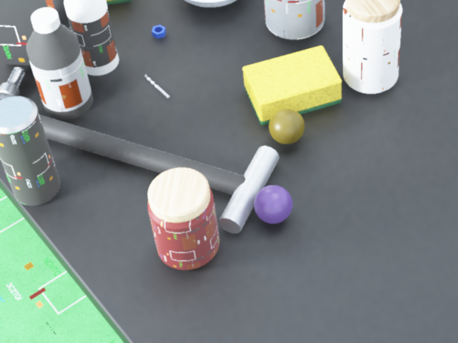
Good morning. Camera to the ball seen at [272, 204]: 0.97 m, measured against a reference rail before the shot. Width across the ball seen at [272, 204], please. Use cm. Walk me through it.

Distance from the camera = 97.0 cm, as given
Opposite edges: (254, 204), (291, 204)
Apparent span = 291 − 254 = 37 px
Focal length ≈ 1020 px
True span = distance from the camera × apparent span ÷ focal length = 97.0 × 37 ÷ 1020 = 3.5 cm
